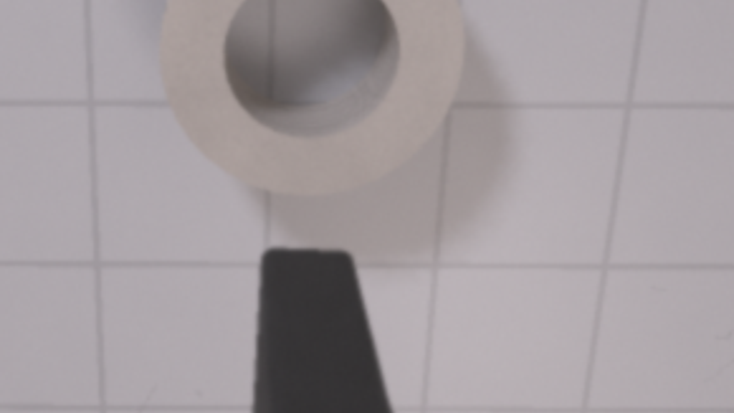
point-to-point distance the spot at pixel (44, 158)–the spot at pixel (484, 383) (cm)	11
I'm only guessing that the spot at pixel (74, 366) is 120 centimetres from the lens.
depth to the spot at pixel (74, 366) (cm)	23.5
